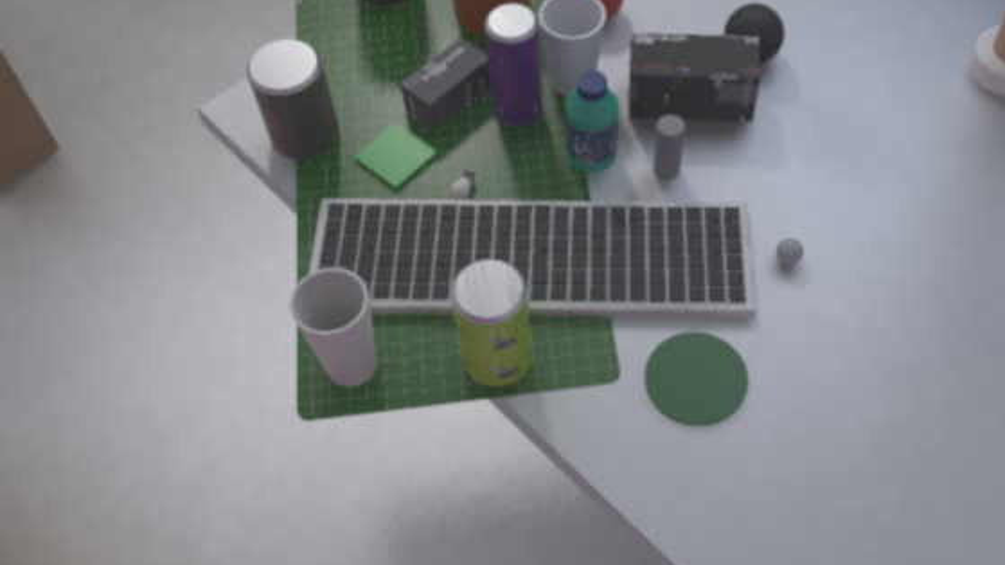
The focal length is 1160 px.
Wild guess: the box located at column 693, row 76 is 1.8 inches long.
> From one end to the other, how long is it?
5.3 inches
